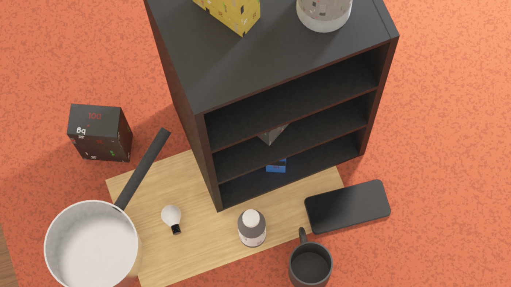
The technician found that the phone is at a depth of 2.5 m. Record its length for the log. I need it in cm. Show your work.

Distance ≈ 250.0 cm (given)
Edge pixels: (308, 217), (386, 196)
Size in the image = √((386 − 308)² + (217 − 196)²) = 81 px
Focal length ≈ 1040 px
True size = distance × size in the image / focal length = 250.0 × 81 / 1040 = 19.5 cm
